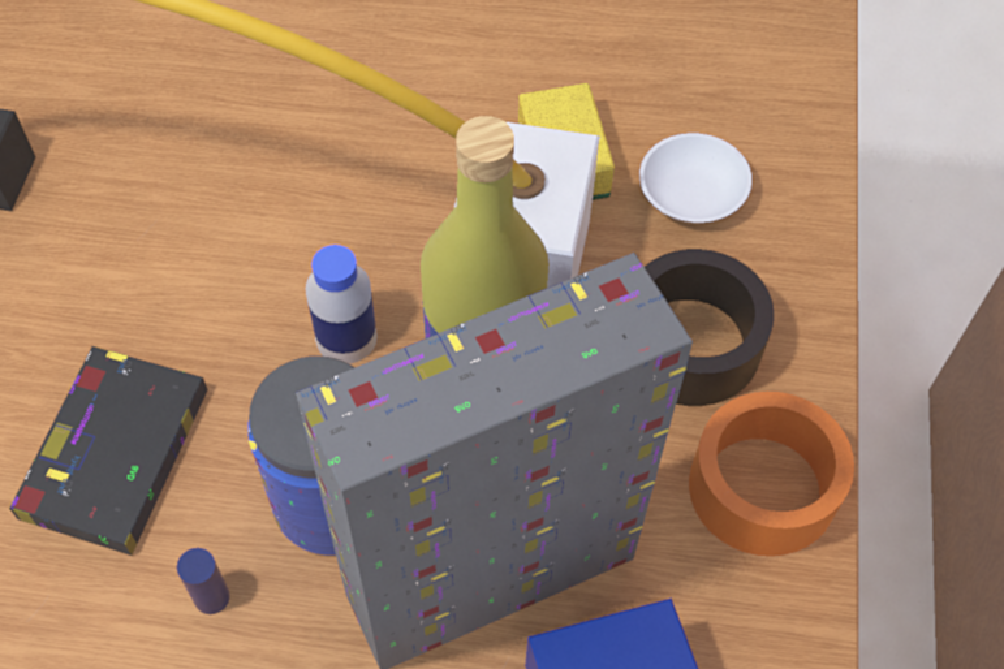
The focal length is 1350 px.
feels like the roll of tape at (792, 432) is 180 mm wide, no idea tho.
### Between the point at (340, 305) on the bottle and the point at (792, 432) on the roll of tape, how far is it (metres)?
0.319

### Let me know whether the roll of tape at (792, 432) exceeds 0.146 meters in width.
no

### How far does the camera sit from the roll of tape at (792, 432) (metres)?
0.919

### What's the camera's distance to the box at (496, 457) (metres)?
0.671

